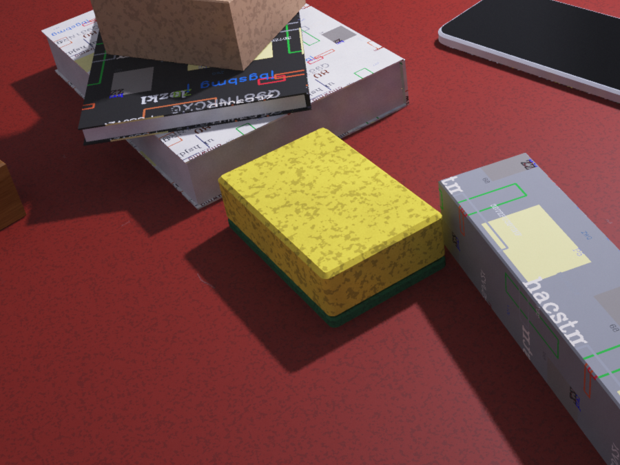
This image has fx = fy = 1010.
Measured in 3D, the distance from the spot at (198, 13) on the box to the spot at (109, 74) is 6.8 centimetres.
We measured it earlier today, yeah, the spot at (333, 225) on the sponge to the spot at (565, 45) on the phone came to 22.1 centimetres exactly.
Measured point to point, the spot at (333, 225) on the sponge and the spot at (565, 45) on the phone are 22.1 centimetres apart.
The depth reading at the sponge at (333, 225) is 45 centimetres.
